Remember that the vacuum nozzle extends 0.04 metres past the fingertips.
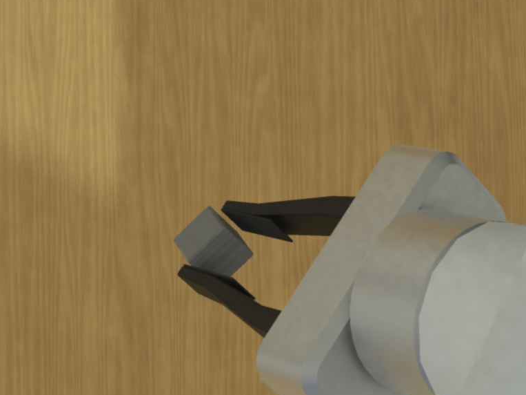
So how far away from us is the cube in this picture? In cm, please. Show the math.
Physical span ≈ 3.1 cm
Endpoints: (189, 223), (235, 271)
Span in the image = sqrt((235 - 189)^2 + (271 - 223)^2) = 66 px
Focal length ≈ 1540 px
Distance from the camera = focal length * physical span / span in the image = 1540 * 3.1 / 66 = 72.3 cm
